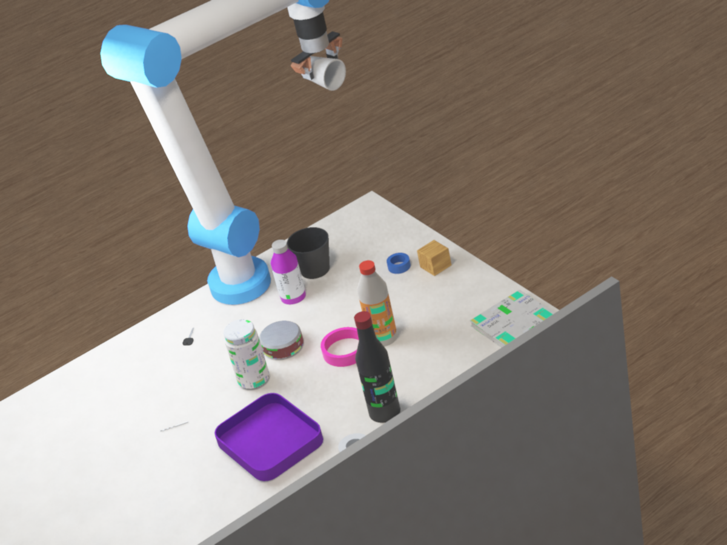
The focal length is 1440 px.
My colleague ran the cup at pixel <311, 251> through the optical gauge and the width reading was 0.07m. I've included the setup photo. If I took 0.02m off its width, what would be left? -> 0.05m
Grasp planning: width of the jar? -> 0.06m
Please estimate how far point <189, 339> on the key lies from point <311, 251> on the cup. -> 0.3m
